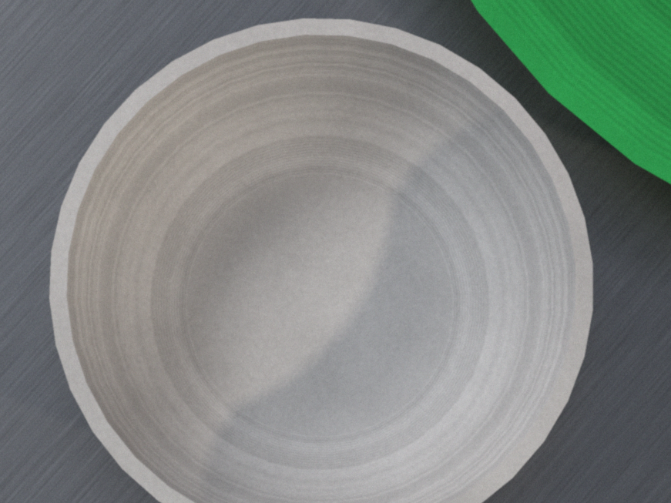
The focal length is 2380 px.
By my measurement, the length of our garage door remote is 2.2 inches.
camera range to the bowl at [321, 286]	17.2 inches.
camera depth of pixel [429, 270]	17.3 inches.
